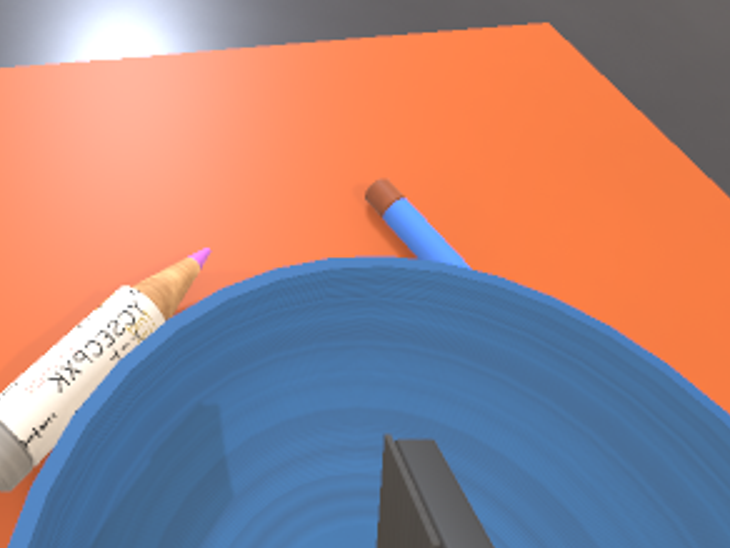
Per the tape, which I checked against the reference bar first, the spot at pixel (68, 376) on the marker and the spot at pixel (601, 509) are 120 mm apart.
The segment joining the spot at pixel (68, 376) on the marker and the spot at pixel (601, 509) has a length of 120 mm.
